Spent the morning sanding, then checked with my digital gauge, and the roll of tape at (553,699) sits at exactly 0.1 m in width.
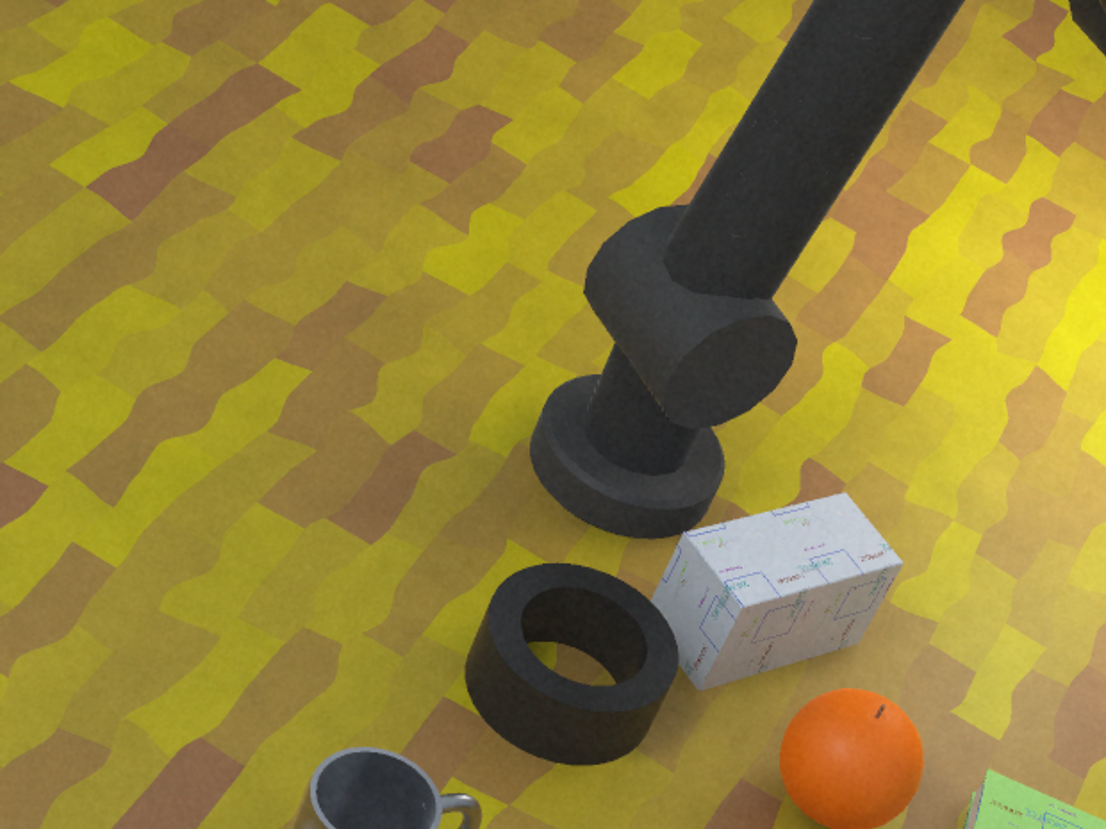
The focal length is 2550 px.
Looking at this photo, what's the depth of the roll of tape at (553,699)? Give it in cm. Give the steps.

Actual size ≈ 10.0 cm (from the question)
Opposite edges: (483, 620), (658, 708)
Size in pixels = √((658 - 483)² + (708 - 620)²) = 196 px
Depth = focal length × actual size / size in pixels = 2550 × 10.0 / 196 = 130.1 cm
